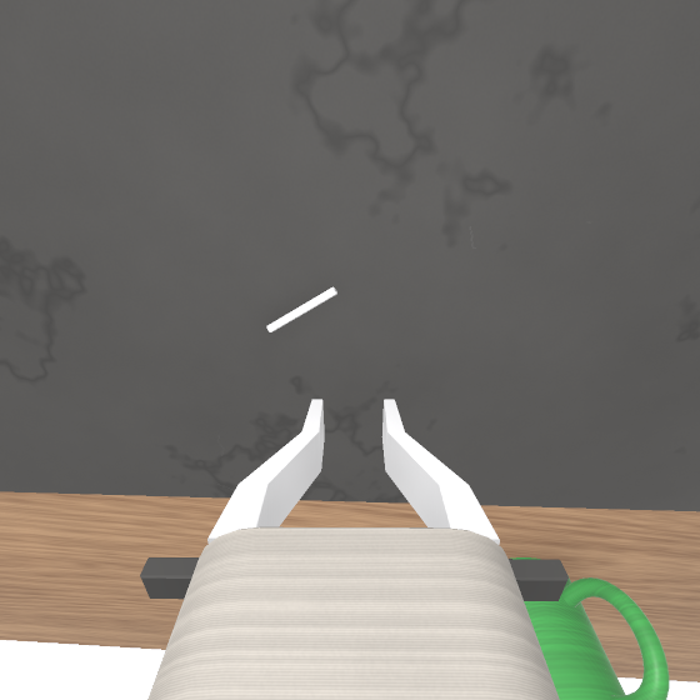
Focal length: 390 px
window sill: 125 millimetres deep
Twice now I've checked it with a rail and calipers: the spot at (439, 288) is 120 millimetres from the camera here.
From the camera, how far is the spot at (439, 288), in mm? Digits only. 120
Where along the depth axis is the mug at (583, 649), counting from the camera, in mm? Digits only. 162
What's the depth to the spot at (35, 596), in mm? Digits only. 207
